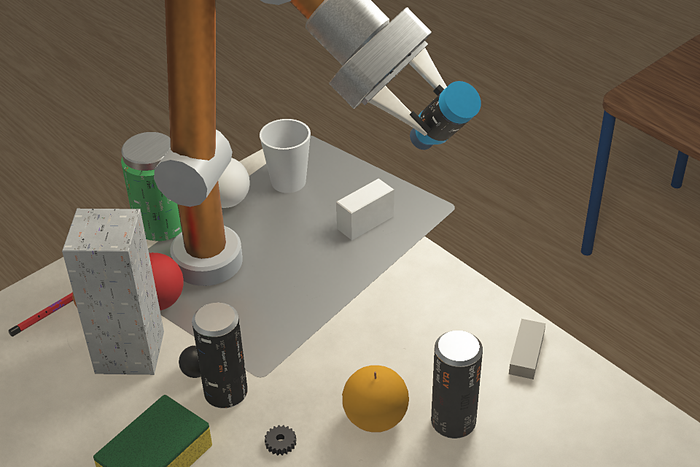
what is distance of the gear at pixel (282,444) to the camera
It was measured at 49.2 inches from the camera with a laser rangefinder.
49.2 inches
